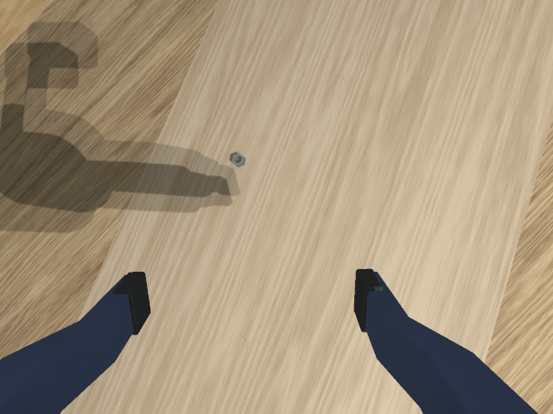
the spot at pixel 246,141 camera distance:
30 cm
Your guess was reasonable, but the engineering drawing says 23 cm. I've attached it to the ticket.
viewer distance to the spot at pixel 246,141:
23 cm
